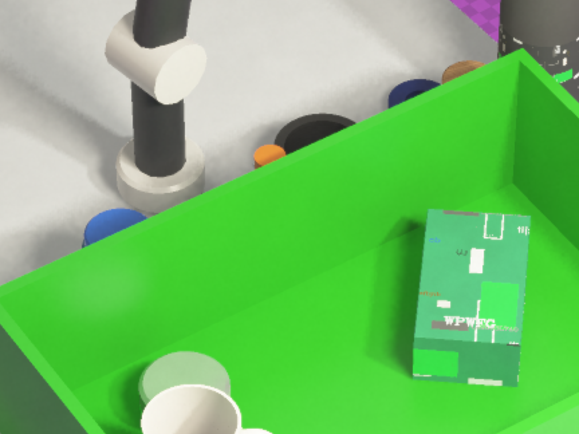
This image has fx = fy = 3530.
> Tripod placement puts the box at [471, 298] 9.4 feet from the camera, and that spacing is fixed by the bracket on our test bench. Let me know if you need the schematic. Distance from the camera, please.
9.4 feet.
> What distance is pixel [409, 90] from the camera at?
10.1 feet.
